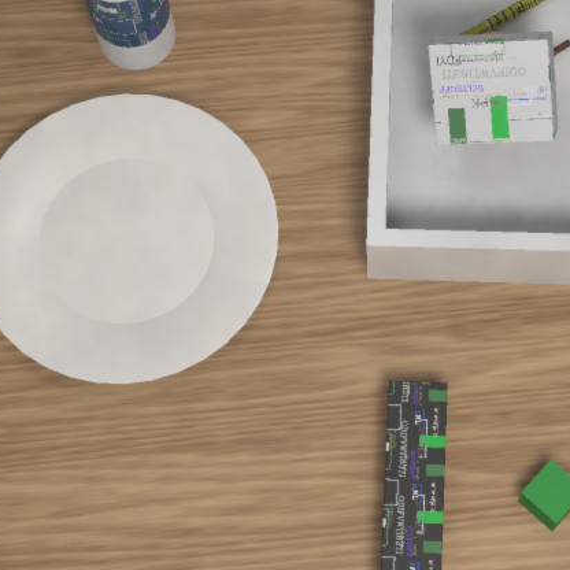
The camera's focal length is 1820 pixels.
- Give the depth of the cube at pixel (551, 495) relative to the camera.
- 1.27 m
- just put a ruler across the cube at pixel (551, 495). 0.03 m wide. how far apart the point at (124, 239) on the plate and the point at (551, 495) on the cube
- 0.34 m
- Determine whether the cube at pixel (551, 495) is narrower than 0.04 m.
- Yep
